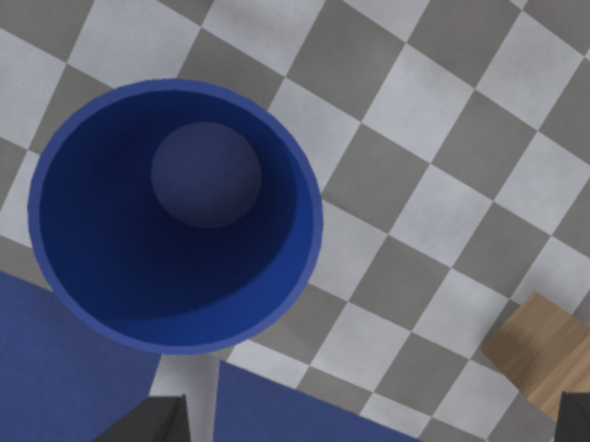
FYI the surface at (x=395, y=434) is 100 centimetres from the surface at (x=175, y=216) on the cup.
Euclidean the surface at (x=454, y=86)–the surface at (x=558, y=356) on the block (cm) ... 15
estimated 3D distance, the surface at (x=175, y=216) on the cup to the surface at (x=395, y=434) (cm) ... 100
